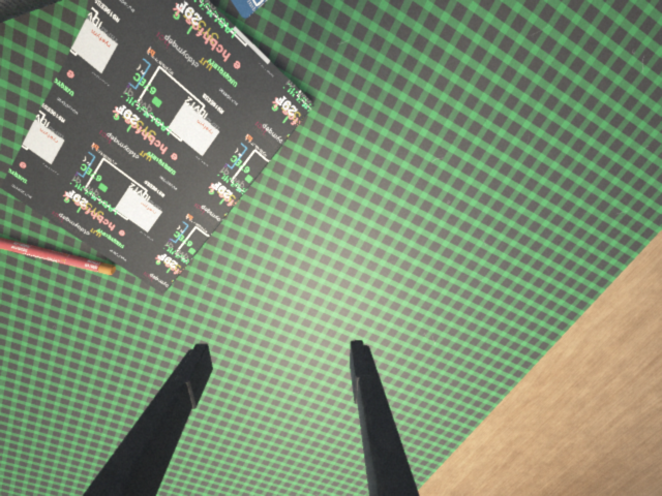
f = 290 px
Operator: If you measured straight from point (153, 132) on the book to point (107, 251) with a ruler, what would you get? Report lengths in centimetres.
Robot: 11 cm
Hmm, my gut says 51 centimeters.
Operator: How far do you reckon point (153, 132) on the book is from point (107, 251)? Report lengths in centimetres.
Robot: 11 cm
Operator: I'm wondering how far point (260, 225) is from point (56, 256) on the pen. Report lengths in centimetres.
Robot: 17.5 cm
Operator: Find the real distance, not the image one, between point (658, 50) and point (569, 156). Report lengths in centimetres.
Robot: 8.6 cm
